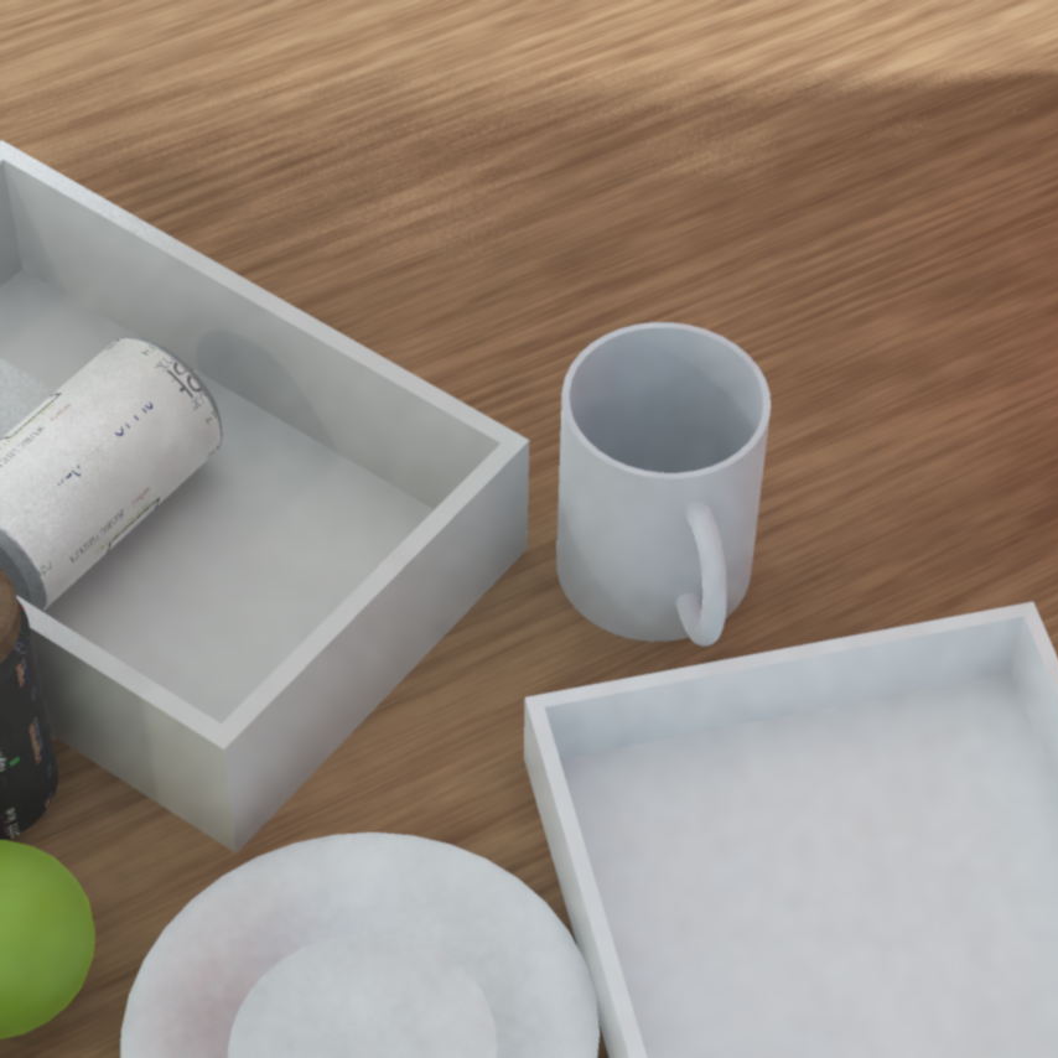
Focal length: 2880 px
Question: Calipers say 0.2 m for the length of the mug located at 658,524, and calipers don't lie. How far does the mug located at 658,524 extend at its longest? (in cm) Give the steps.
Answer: True size = 20.0 cm (as stated)
There's nothing to calculate: the length is 20.0 cm.
